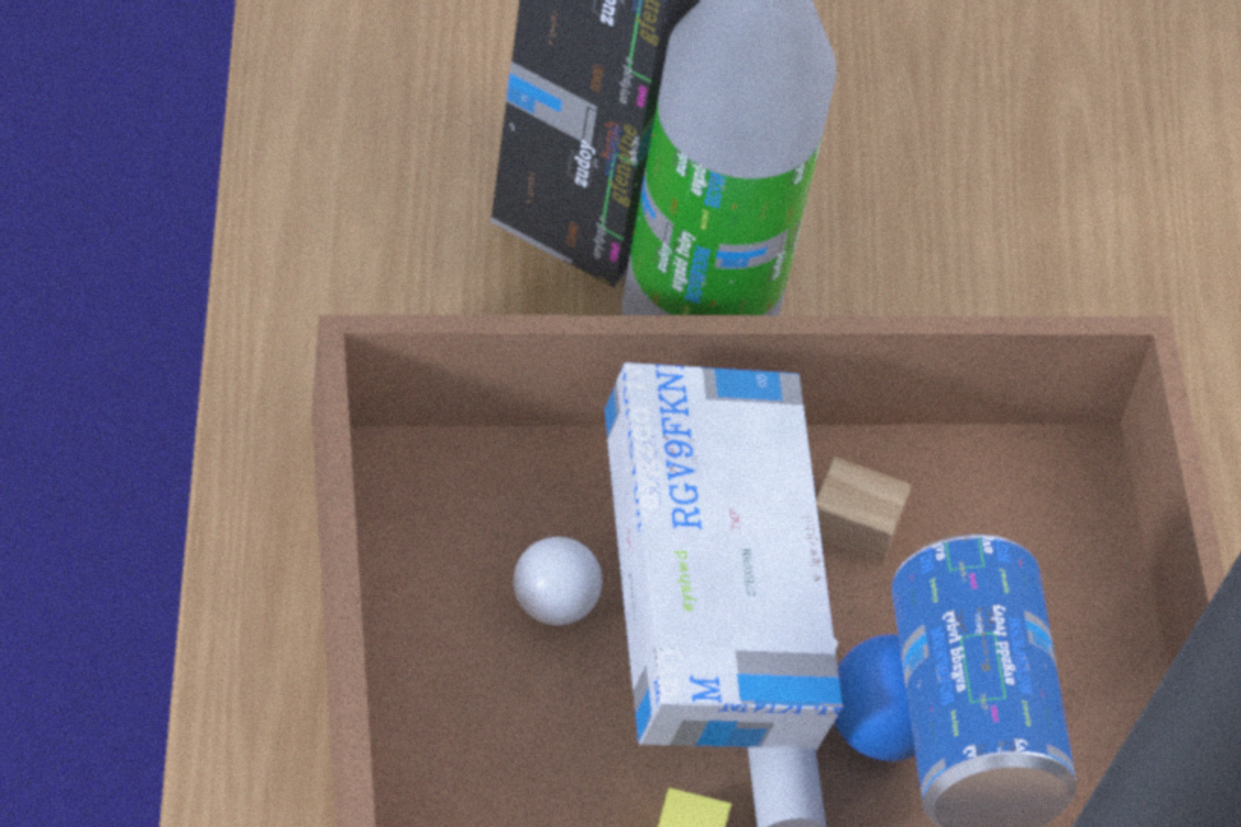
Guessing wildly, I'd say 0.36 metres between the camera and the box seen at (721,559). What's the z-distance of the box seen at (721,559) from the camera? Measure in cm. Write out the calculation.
True size: about 8.9 cm
Opposite edges: (620, 566), (819, 546)
Size in pixels = sqrt((819 - 620)^2 + (566 - 546)^2) = 200 px
Focal length: about 3790 px
Distance = focal length * true size / size in pixels = 3790 * 8.9 / 200 = 168.7 cm
